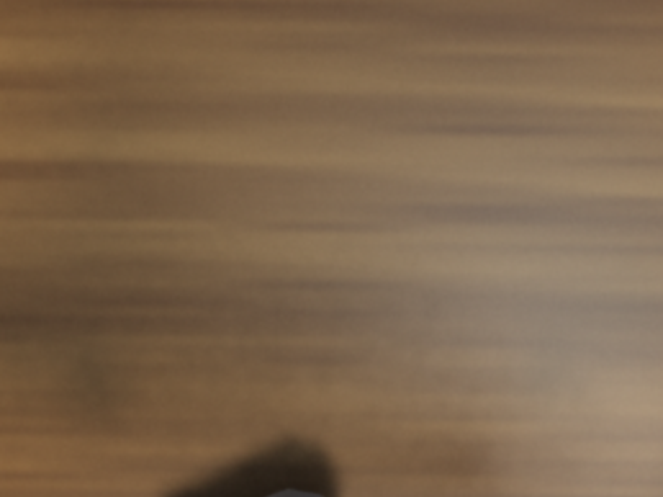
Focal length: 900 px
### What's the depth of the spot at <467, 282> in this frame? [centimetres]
17.7 centimeters

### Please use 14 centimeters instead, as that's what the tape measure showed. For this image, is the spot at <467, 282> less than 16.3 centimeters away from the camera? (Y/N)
Y

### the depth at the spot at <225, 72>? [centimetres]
13.6 centimeters

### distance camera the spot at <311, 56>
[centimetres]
13.6 centimeters

